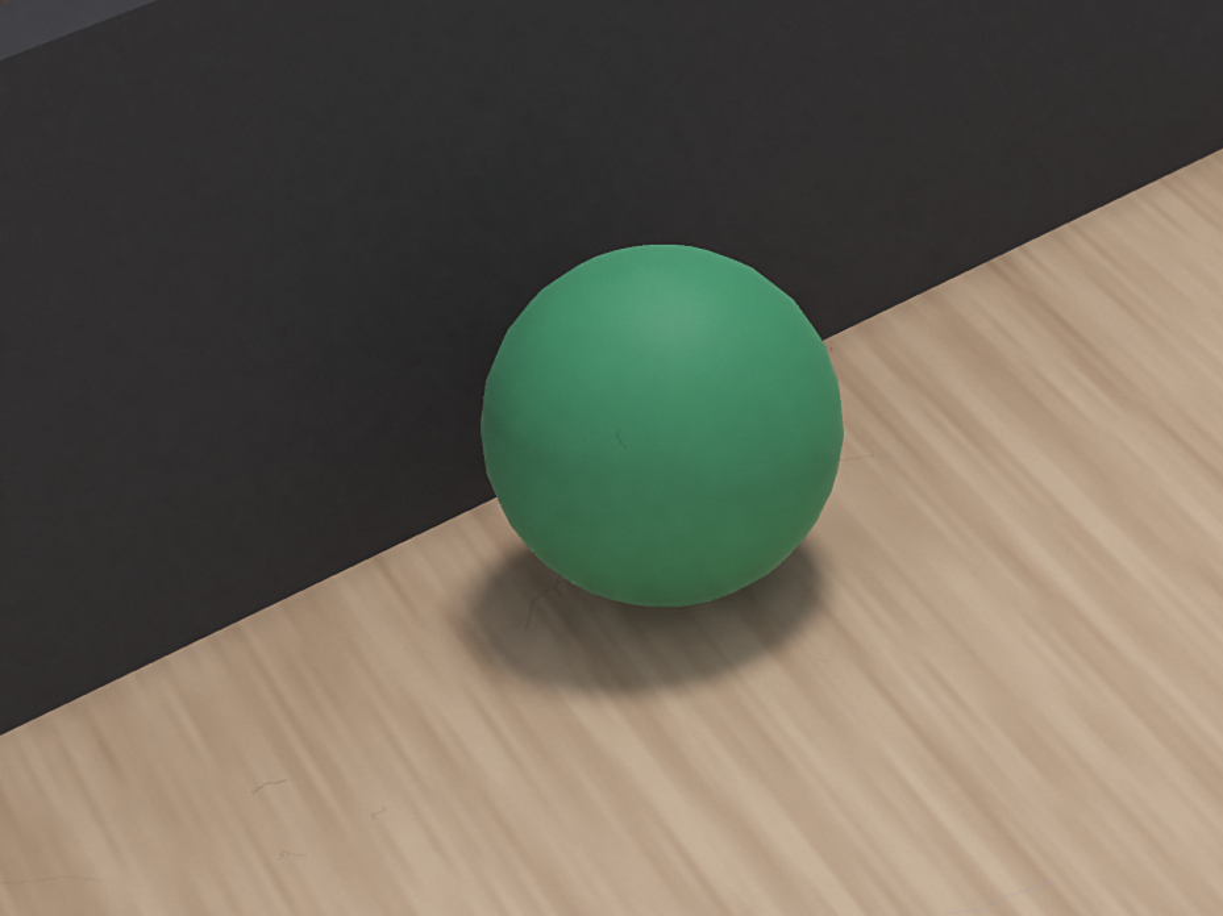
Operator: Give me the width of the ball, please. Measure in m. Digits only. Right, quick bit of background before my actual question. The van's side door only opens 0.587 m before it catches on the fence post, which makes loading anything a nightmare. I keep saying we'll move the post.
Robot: 0.039
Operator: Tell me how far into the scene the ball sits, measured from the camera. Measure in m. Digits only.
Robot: 0.468
